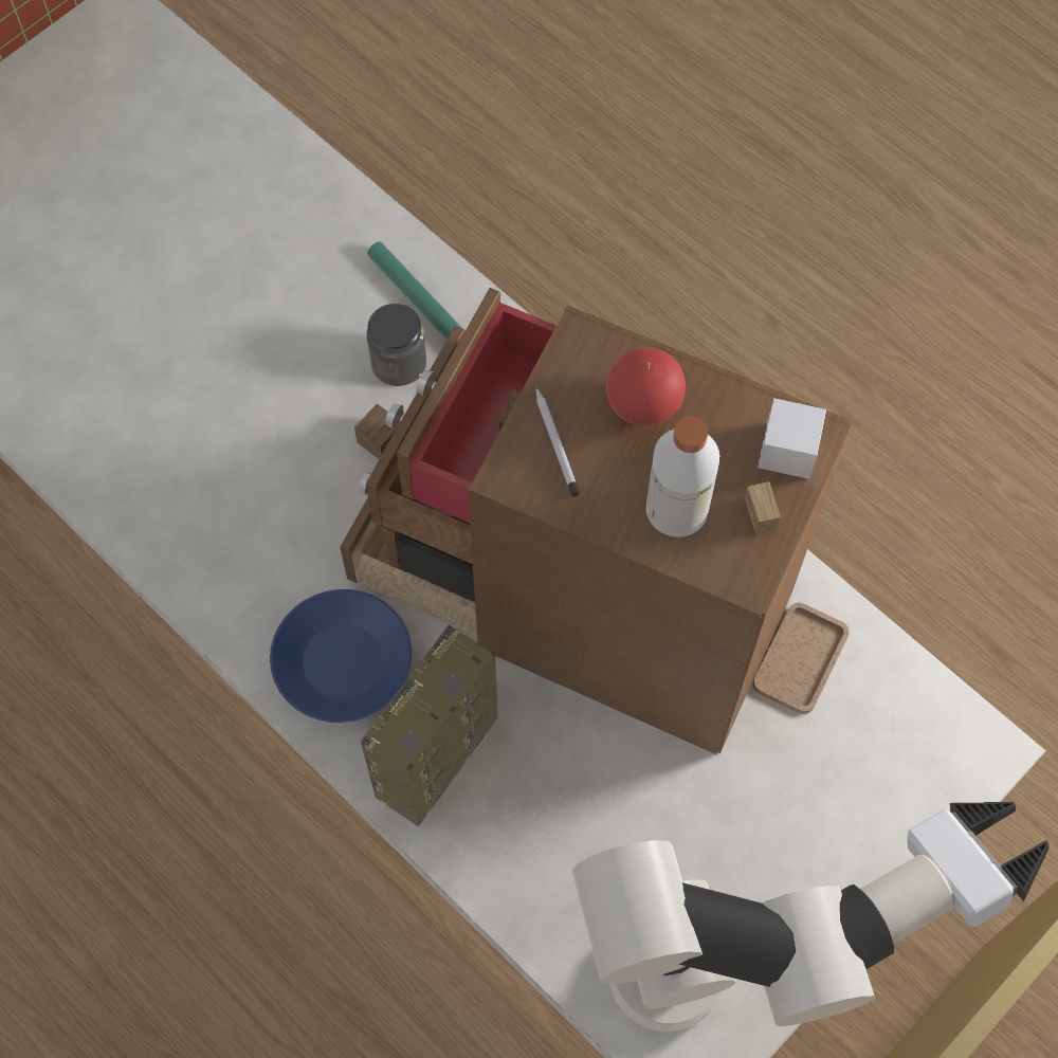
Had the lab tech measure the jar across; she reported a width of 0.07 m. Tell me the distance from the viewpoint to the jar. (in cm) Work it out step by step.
Physical size: about 7.0 cm, as given
Endpoints: (368, 348), (424, 340)
Apparent size = sqrt((424 - 368)^2 + (348 - 340)^2) = 57 px
Focal length: about 1830 px
Depth = focal length * physical size / apparent size = 1830 * 7.0 / 57 = 224.7 cm
